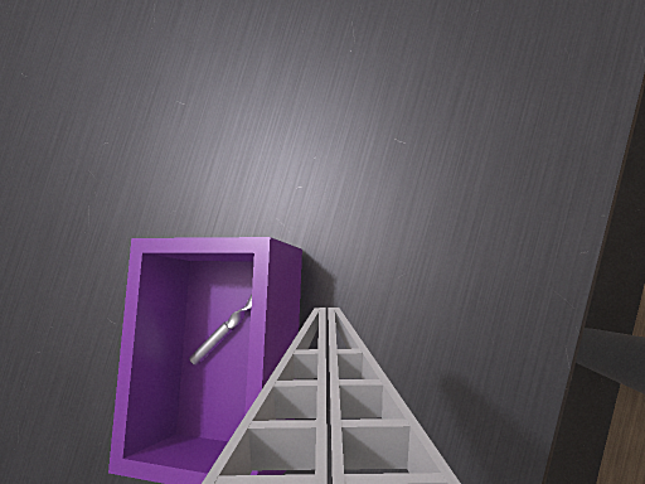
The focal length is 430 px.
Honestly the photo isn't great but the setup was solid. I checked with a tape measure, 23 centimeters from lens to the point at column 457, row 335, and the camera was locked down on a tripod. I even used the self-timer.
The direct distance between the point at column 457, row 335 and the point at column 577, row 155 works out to 11 centimeters.
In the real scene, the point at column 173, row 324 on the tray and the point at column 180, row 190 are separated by 9 centimeters, point to point.
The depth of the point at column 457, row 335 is 23 centimeters.
